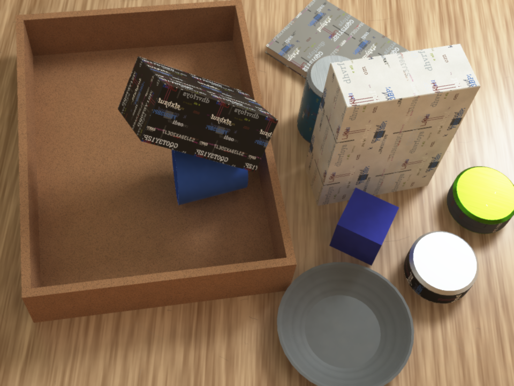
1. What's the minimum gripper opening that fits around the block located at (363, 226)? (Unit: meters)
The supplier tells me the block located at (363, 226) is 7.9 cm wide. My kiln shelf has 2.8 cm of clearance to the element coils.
0.079 m.
